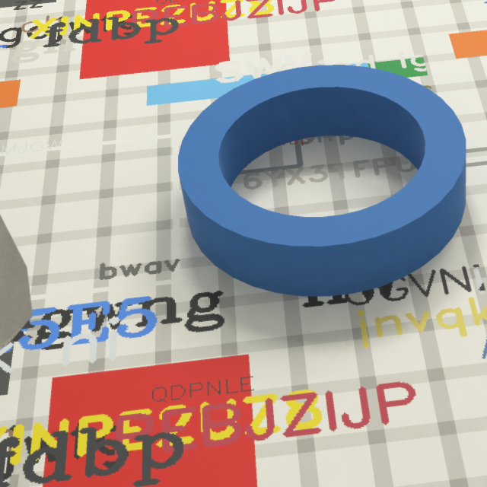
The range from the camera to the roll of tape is 16.4 inches.
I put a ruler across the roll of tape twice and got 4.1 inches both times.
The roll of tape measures 4.1 inches across.
